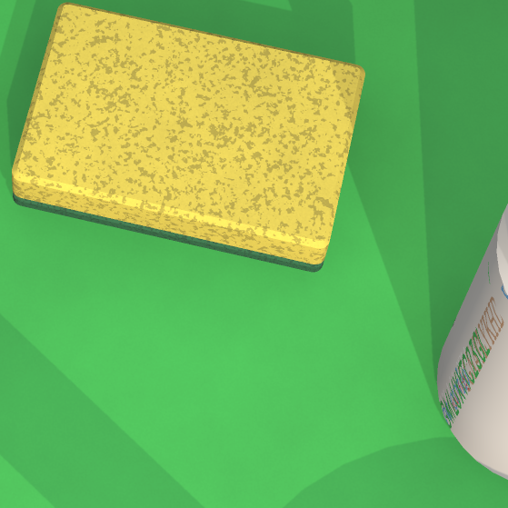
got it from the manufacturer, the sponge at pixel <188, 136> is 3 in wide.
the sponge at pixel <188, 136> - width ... 3 in
